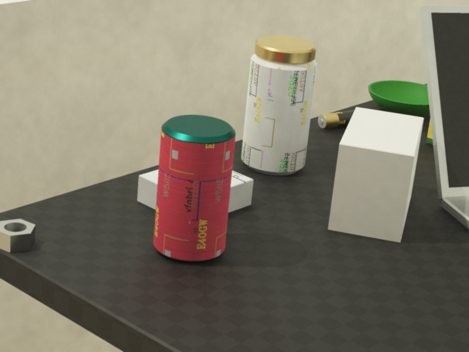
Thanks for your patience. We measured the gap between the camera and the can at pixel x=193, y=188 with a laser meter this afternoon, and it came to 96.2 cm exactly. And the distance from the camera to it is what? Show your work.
Depth ≈ 96.2 cm (given)
There's nothing to calculate: the depth is 96.2 cm.
